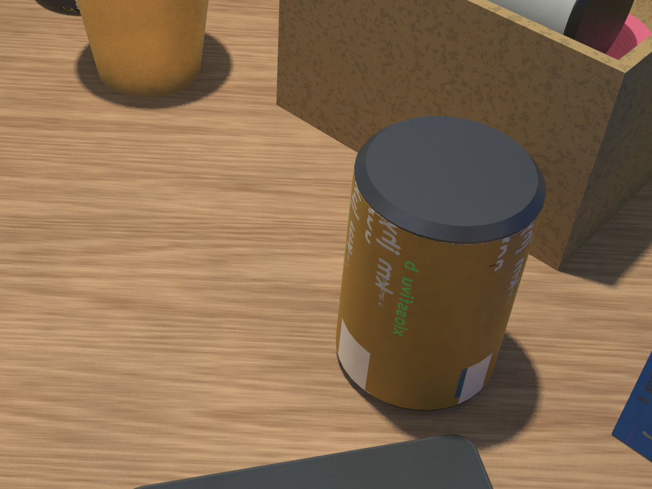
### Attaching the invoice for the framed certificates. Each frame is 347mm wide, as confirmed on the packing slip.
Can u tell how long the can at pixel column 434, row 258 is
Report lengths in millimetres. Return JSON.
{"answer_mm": 126}

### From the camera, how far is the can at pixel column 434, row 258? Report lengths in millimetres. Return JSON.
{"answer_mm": 332}

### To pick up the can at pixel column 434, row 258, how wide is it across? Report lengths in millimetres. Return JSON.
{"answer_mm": 71}

